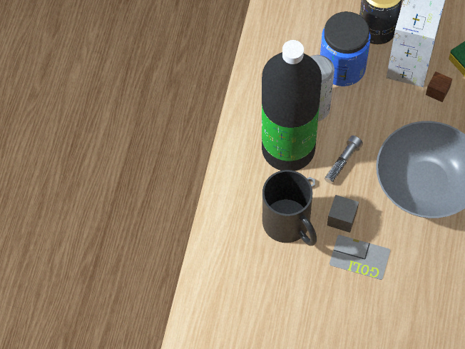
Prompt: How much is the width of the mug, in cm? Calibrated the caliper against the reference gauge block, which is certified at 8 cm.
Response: About 7 cm.

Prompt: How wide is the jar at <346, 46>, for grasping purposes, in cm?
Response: About 8 cm.

